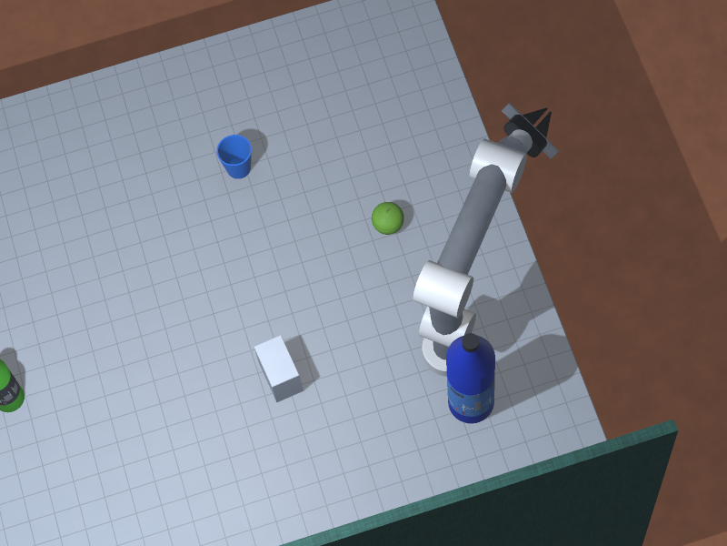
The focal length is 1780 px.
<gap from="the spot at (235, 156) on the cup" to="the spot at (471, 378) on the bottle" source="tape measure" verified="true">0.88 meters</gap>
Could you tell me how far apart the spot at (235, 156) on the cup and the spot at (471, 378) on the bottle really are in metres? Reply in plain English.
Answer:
It comes to 0.88 meters.
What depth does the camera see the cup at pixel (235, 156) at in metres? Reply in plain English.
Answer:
Depth: 4.13 meters.
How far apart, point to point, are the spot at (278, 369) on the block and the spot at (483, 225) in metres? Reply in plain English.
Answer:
Straight line: 0.55 meters.
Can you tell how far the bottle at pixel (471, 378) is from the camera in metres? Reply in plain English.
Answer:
3.6 meters from the camera.
